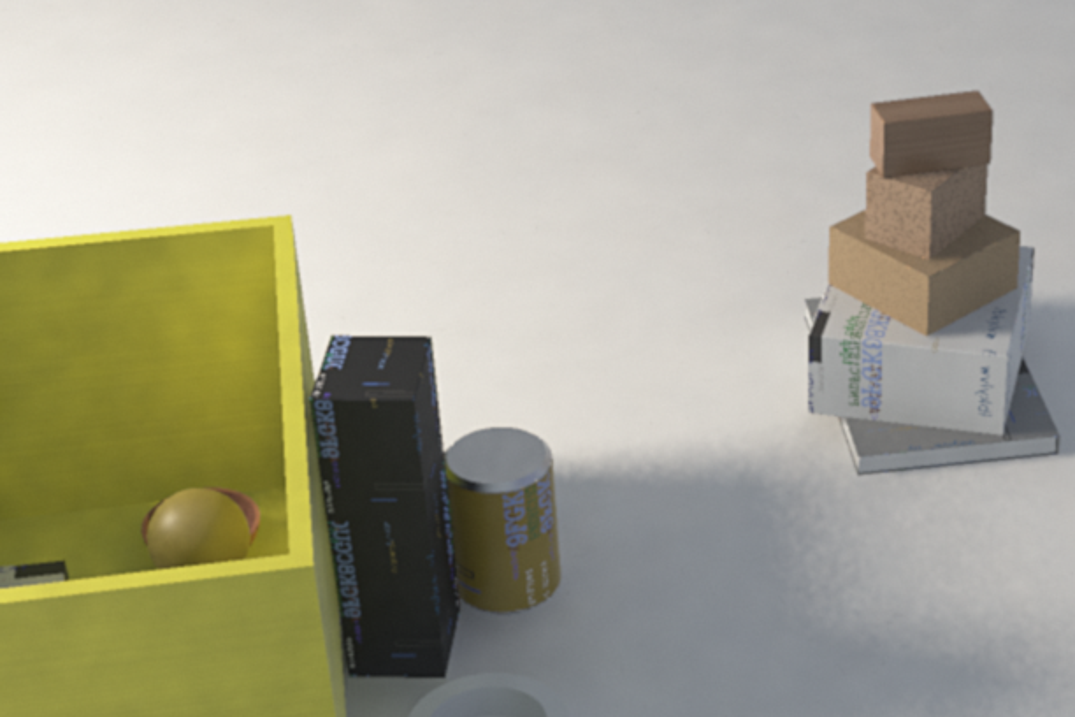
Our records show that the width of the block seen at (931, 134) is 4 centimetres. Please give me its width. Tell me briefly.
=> I'll go with the given 4 centimetres.
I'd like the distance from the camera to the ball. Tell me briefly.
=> That's 122 centimetres.
